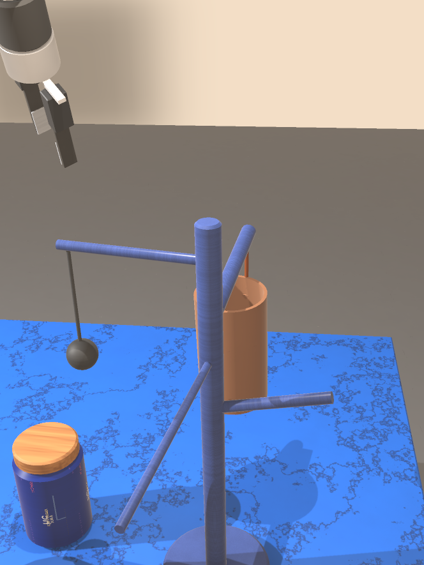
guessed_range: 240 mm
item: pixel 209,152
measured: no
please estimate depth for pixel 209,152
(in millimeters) About 4118 mm
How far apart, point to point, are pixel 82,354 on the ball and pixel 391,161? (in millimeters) About 3604 mm
